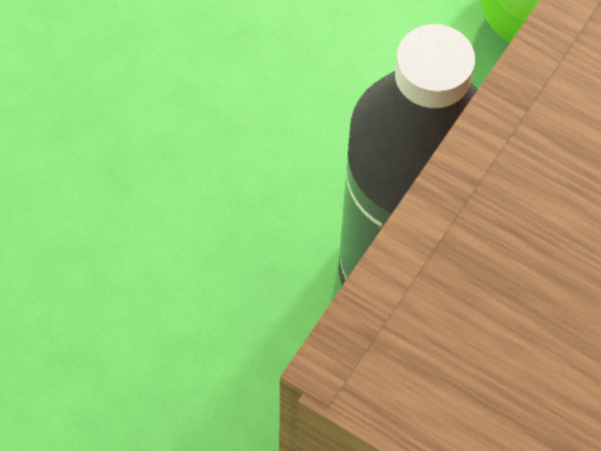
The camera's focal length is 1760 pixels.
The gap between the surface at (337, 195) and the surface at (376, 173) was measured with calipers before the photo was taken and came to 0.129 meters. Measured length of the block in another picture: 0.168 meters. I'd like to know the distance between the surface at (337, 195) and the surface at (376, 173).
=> I get 0.129 meters.
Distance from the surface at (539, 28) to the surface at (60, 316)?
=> 0.278 meters
